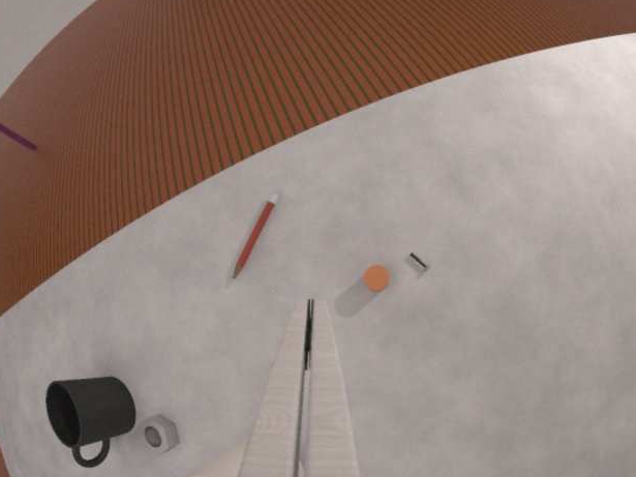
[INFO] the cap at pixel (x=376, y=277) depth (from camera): 25 cm.
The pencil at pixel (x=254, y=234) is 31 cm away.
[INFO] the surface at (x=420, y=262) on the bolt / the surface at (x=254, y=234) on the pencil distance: 16 cm.
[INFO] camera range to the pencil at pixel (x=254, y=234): 31 cm.
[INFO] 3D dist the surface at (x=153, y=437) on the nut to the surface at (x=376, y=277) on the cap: 31 cm.
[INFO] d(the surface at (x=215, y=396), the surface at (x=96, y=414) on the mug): 14 cm.
